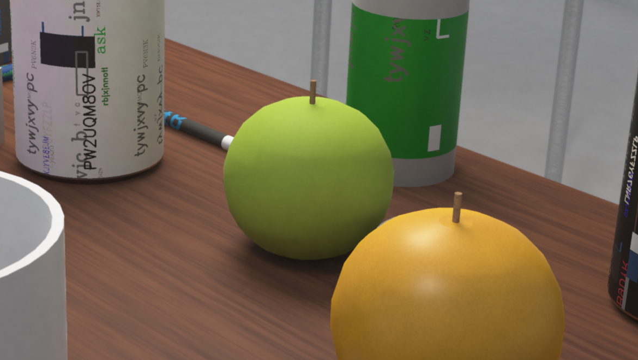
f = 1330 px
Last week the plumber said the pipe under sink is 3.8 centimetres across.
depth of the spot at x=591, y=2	353.5 centimetres
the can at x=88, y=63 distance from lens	61.9 centimetres
